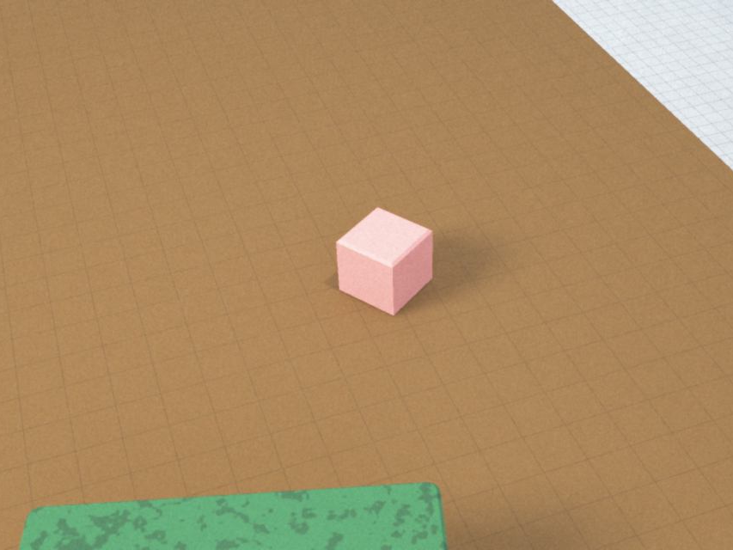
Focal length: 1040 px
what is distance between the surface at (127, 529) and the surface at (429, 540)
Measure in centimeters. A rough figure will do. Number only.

8

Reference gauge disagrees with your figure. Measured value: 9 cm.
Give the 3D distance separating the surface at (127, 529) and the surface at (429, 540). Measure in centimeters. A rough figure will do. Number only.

9

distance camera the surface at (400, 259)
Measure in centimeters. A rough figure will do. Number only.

42

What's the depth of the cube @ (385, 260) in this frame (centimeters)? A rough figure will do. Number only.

42

